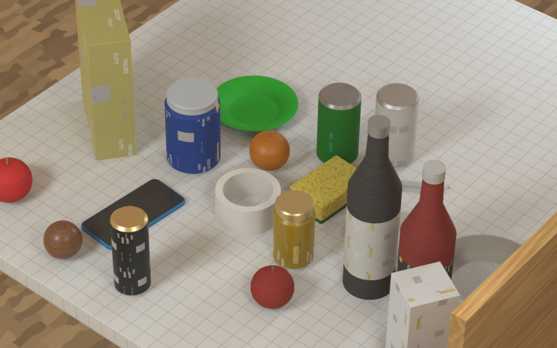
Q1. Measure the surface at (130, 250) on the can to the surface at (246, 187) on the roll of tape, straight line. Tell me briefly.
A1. About 0.28 m apart.

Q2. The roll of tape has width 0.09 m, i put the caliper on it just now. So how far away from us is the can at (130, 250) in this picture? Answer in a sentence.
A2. The depth is 2.49 m.

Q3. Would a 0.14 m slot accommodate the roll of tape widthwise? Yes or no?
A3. yes

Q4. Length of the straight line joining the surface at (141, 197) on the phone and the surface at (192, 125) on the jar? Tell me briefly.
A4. Straight line: 0.14 m.

